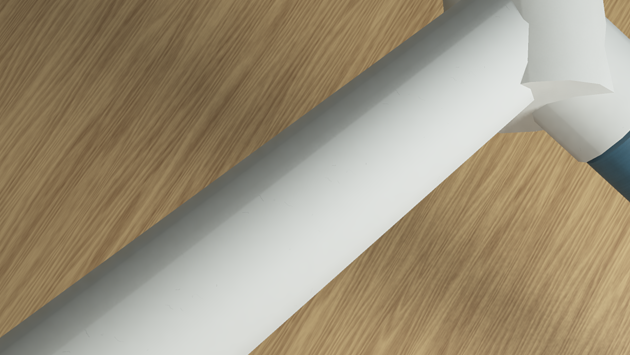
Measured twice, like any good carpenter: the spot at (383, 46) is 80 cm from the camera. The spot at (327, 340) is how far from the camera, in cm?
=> 73.9
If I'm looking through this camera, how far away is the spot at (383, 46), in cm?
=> 80
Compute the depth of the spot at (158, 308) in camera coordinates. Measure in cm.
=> 33.4
